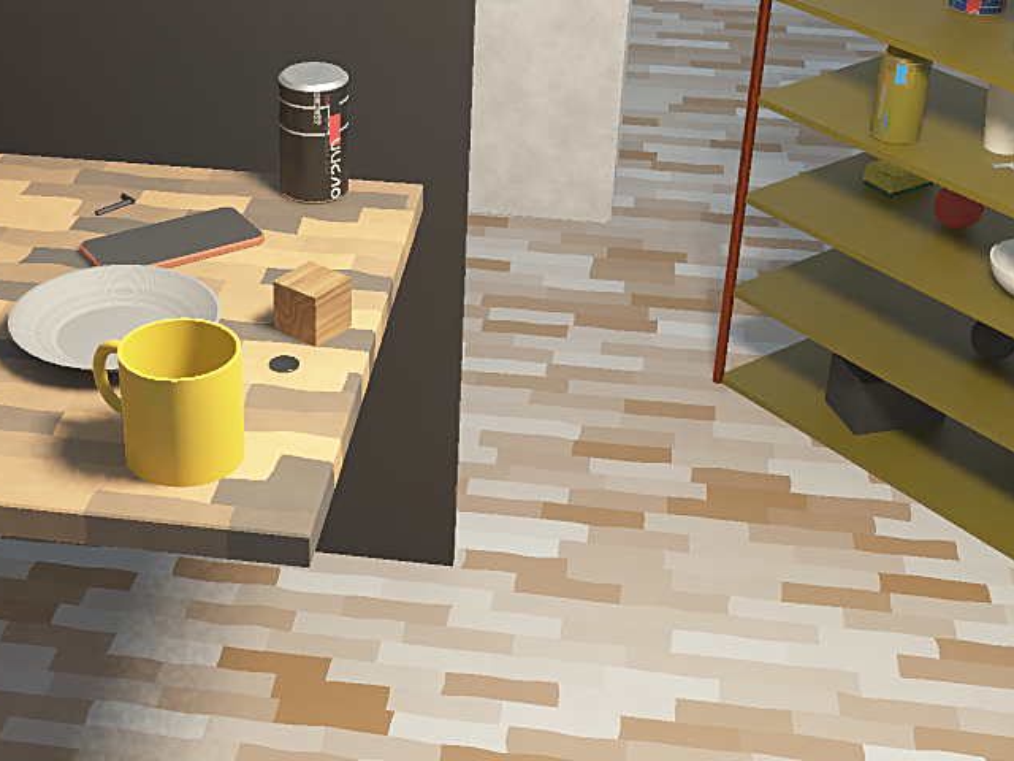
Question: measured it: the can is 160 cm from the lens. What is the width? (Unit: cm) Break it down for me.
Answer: Distance = 160.0 cm (your figure)
Endpoints: (279, 133), (347, 133)
Span in the image = 347 − 279 = 68 px
Focal length ≈ 1780 px
True span = distance × span in the image ÷ focal length = 160.0 × 68 ÷ 1780 = 6.1 cm
